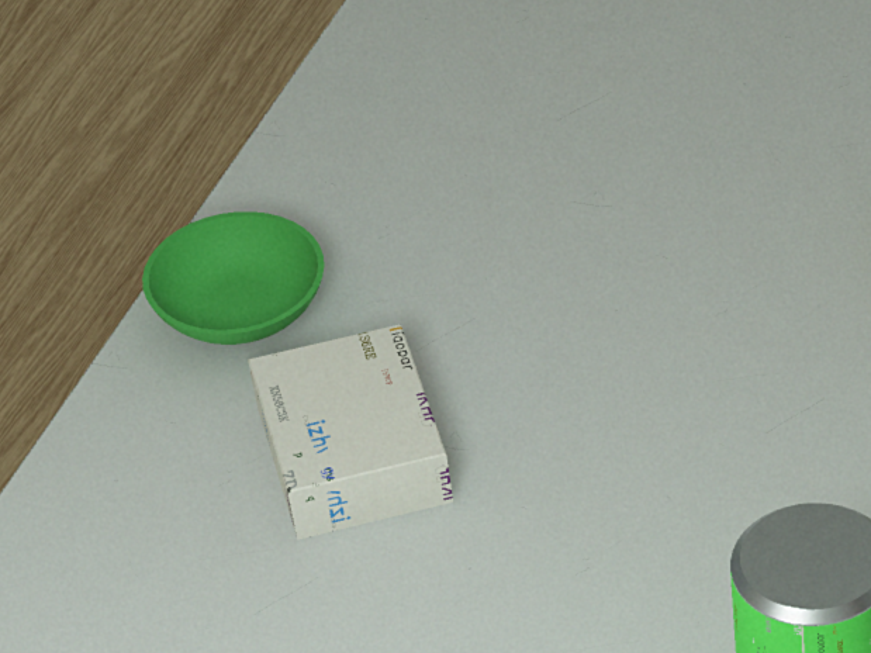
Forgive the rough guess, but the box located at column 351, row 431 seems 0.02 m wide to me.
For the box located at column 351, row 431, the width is 0.07 m.
